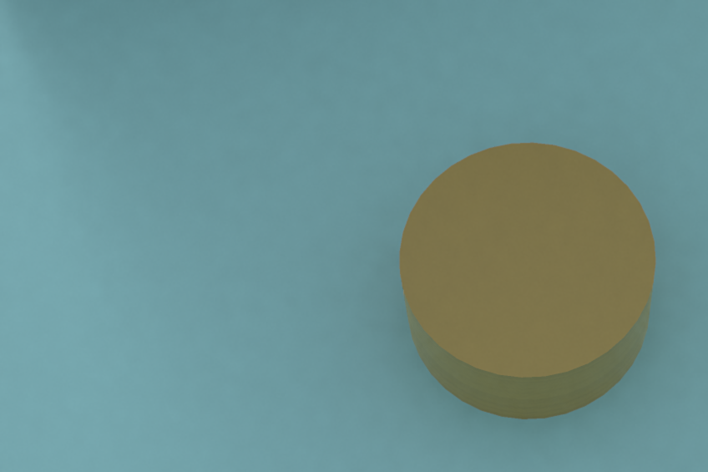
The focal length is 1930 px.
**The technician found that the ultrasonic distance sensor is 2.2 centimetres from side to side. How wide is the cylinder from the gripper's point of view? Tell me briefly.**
Approximately 4.2 centimetres.

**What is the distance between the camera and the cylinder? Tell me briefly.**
That's 32.3 centimetres.

